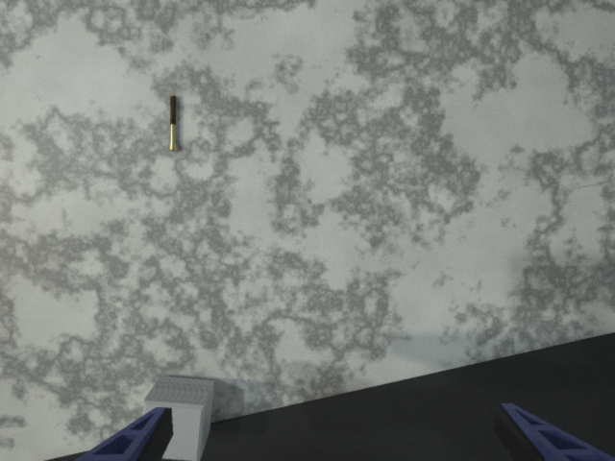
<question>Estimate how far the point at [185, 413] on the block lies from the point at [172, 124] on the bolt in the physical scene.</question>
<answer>0.139 metres</answer>
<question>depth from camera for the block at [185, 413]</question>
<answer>0.2 metres</answer>
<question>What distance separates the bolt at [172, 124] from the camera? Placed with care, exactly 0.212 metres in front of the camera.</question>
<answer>0.212 metres</answer>
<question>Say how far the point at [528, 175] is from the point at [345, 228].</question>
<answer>0.101 metres</answer>
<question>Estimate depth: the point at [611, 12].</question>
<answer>0.22 metres</answer>
